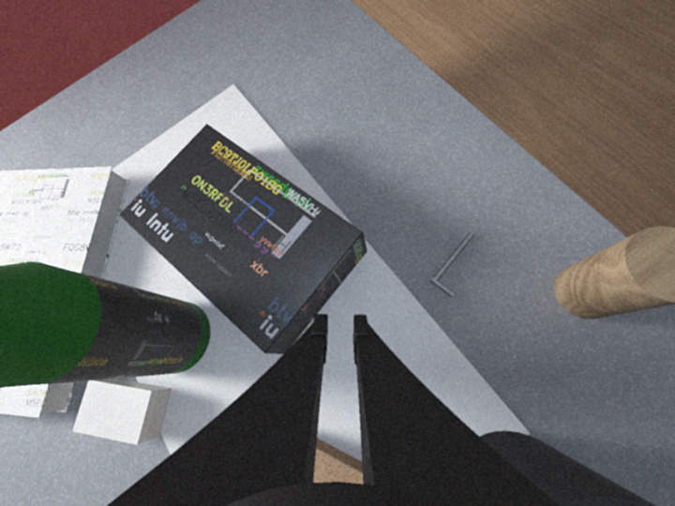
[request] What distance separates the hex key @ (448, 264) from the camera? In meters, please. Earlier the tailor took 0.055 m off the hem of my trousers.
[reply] 0.261 m
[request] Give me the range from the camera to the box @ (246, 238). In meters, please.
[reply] 0.247 m
